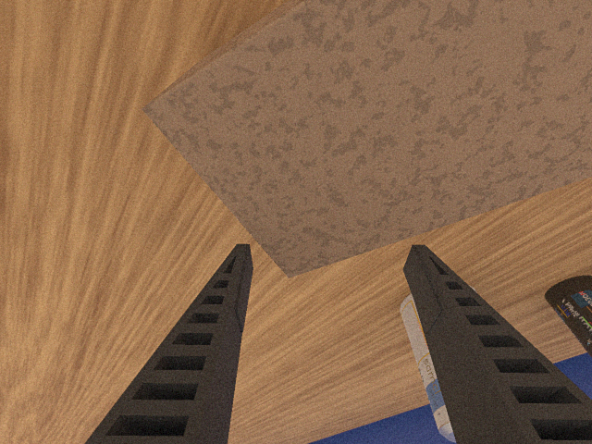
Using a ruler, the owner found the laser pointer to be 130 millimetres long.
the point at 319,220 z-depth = 114 millimetres
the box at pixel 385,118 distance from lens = 87 millimetres
